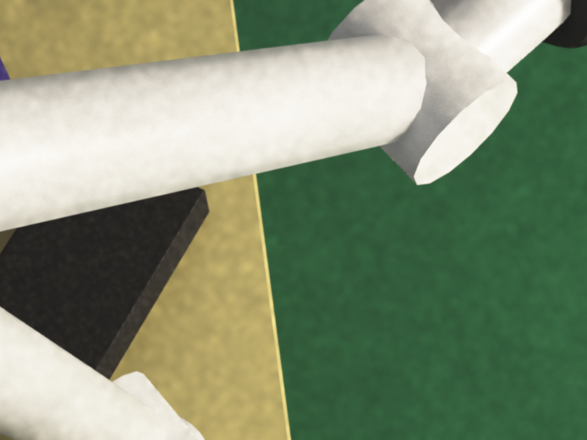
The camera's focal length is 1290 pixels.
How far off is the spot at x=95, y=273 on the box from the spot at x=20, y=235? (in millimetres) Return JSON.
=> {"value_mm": 56}
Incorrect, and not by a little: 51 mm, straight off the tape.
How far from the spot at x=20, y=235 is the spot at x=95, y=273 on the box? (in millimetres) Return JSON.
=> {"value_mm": 51}
